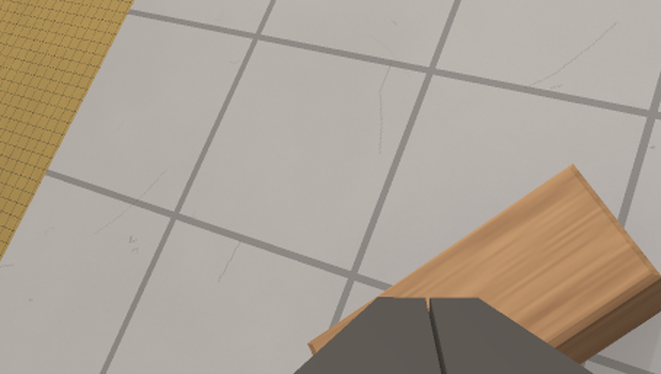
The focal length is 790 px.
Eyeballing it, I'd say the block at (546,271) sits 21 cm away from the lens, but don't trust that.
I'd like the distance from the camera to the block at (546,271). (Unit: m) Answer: ~0.153 meters
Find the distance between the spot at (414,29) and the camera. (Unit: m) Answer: ~0.221 meters
